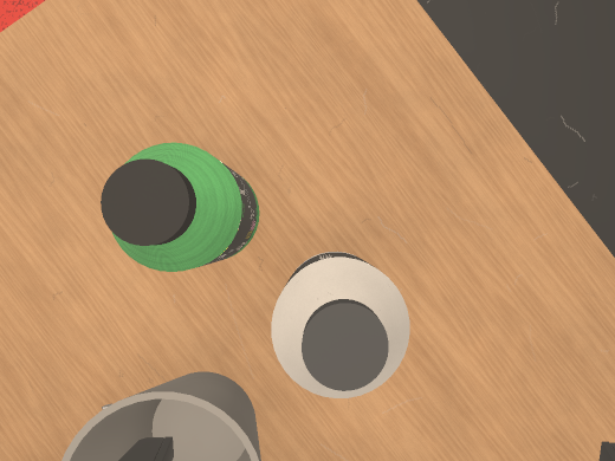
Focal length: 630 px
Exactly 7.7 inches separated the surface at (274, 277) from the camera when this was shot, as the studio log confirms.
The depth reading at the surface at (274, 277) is 7.7 inches.
